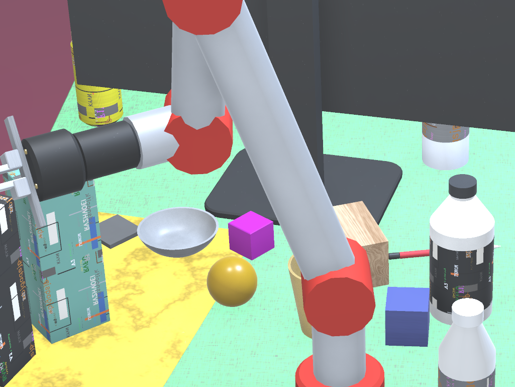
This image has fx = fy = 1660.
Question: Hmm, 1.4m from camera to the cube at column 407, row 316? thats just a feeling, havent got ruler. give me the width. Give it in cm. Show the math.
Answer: Depth: about 176.4 cm
Edge pixels: (385, 316), (429, 316)
Apparent size = 429 - 385 = 44 px
Real size = depth * apparent size / focal length = 176.4 * 44 / 1660 = 4.7 cm
